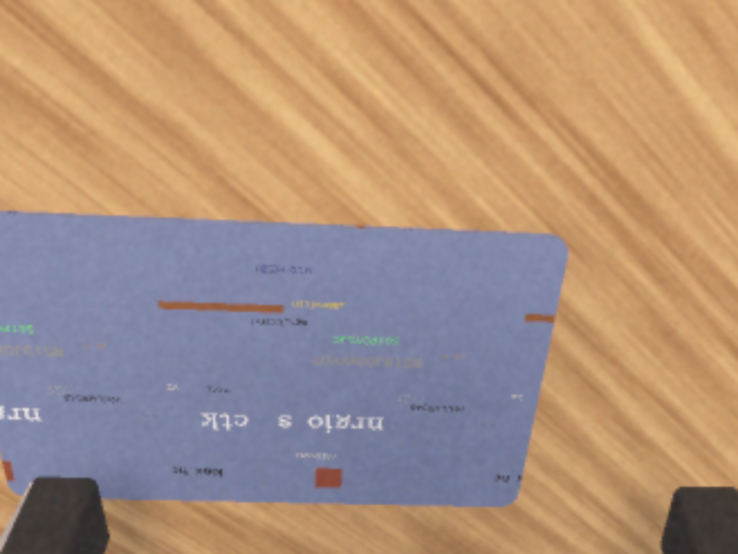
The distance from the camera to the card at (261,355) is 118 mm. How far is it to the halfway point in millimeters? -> 59 mm
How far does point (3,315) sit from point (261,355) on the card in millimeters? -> 32 mm
